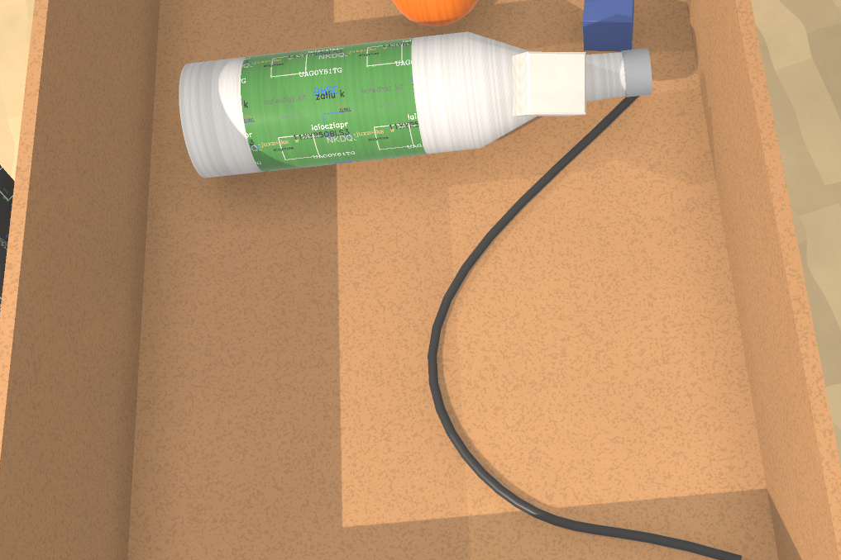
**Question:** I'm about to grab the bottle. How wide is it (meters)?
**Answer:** 0.073 m

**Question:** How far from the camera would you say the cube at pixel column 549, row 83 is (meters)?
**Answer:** 0.739 m

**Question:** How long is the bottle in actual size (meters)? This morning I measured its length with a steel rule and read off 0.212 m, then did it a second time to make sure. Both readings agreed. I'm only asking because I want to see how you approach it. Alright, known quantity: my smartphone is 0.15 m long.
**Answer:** 0.212 m

